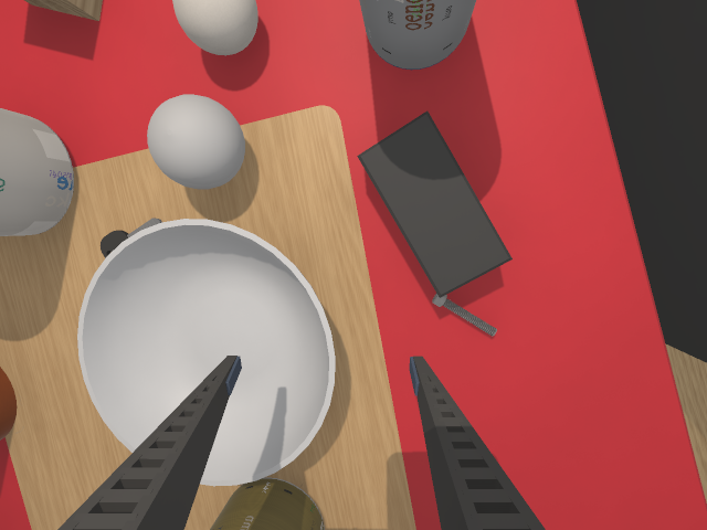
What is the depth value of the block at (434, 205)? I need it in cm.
Approx. 16.6 cm.

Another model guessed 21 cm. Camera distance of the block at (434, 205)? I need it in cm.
Approx. 16.6 cm.

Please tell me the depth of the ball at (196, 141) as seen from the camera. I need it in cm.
Approx. 16.4 cm.

